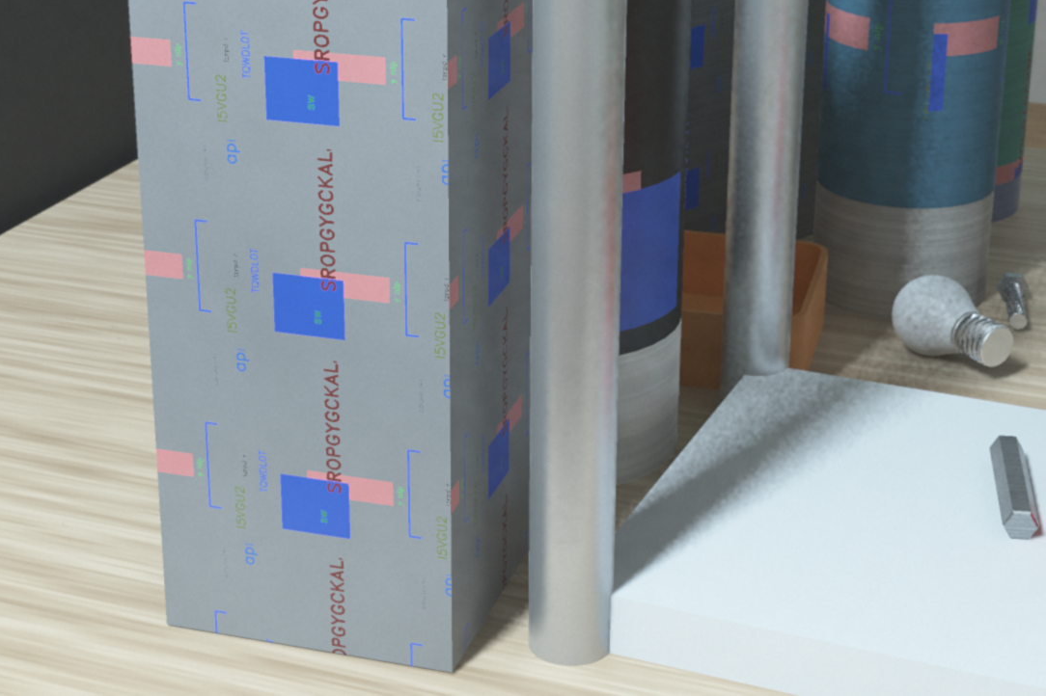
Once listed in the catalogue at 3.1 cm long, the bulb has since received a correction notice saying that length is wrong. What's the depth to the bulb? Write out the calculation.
Real size ≈ 3.9 cm
Edge pixels: (902, 288), (989, 366)
Size in pixels = √((989 − 902)² + (366 − 288)²) = 117 px
Focal length ≈ 2140 px
Distance from the camera = focal length × real size / size in pixels = 2140 × 3.9 / 117 = 71.3 cm
